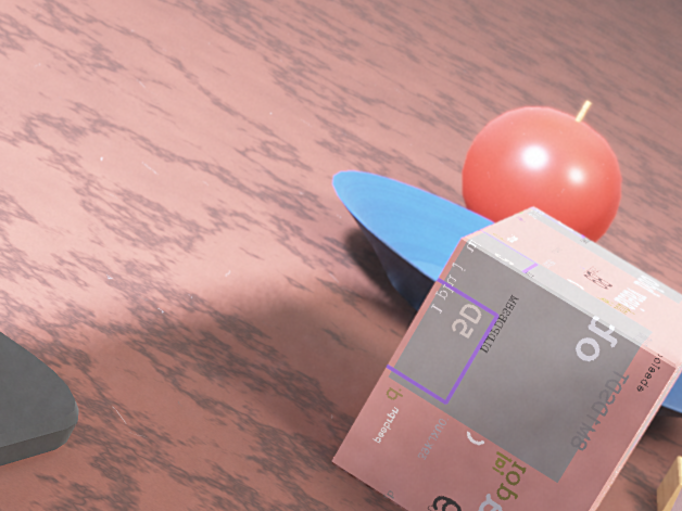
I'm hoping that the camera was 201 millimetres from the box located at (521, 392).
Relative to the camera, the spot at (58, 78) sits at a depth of 895 millimetres.
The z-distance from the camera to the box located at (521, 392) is 608 millimetres.
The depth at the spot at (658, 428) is 878 millimetres.
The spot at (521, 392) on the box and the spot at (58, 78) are 349 millimetres apart.
